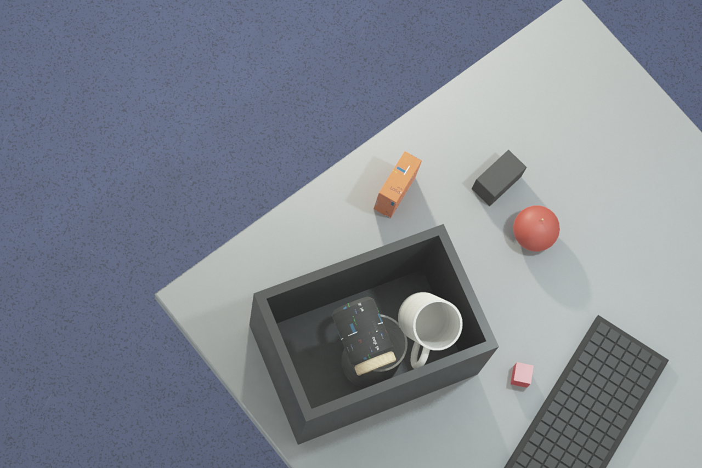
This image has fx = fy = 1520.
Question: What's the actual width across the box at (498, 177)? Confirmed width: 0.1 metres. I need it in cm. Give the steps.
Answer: True span = 10.0 cm (your figure)
So the width is 10.0 cm.
